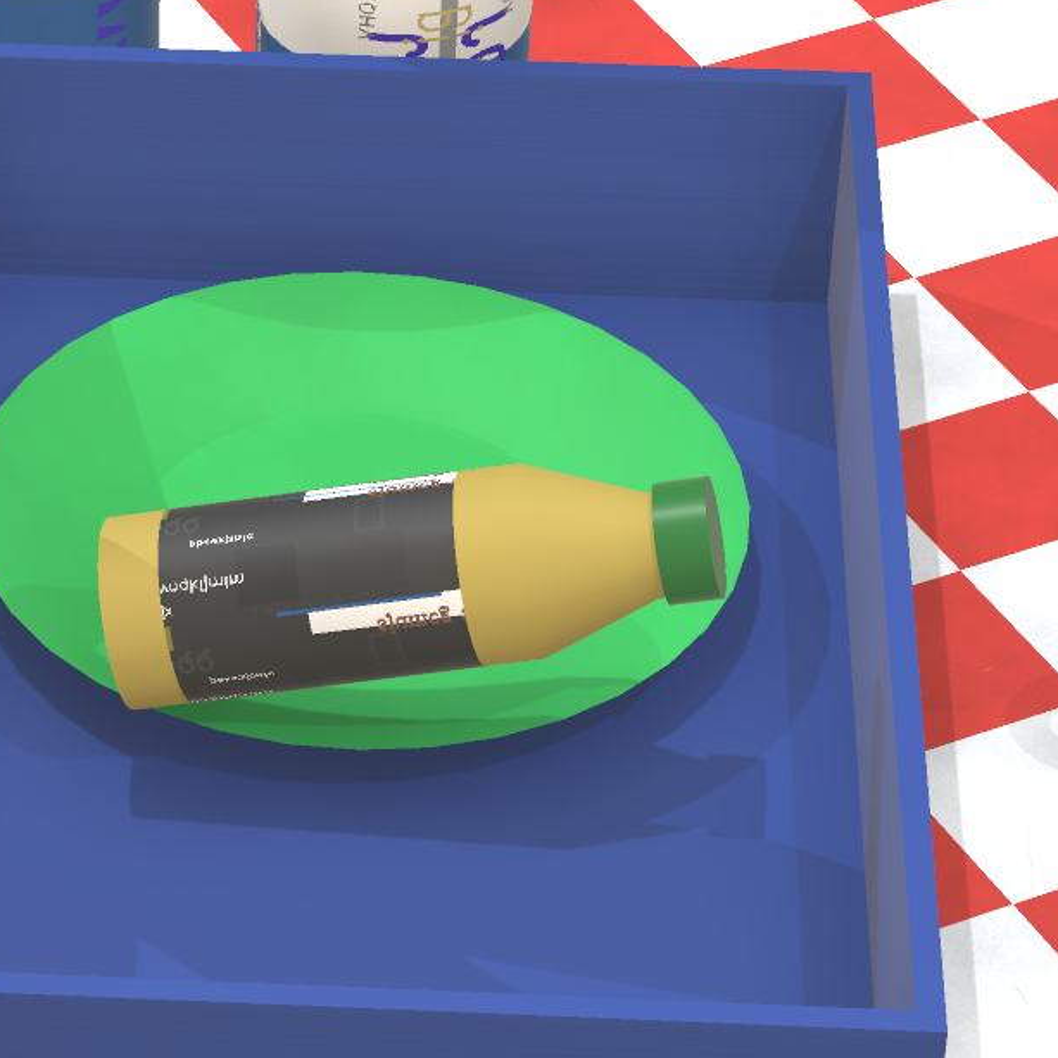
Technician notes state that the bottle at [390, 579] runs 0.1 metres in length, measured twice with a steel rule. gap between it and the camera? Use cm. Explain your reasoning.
Real size ≈ 10.0 cm (as stated)
Edge pixels: (103, 614), (723, 537)
Apparent size = √((723 - 103)² + (614 - 537)²) = 625 px
Focal length ≈ 6150 px
Distance from the camera = focal length · real size / apparent size = 6150 · 10.0 / 625 = 98.4 cm
